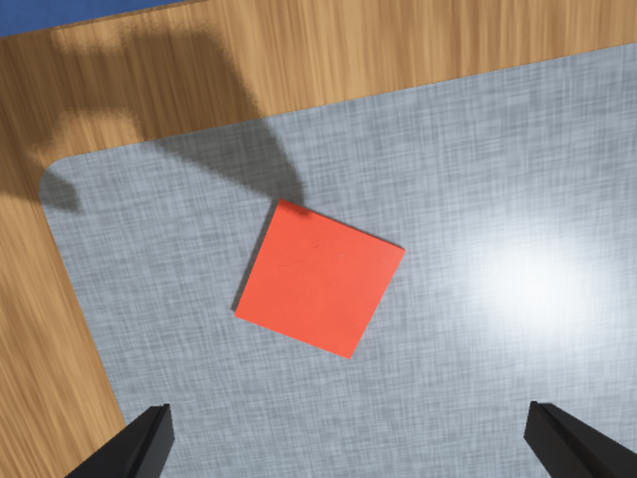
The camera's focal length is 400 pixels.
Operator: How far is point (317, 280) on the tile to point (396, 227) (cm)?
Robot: 4
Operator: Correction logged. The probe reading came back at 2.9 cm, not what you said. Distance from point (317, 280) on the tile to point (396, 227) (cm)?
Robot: 2.9
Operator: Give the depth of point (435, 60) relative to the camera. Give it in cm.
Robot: 11.2
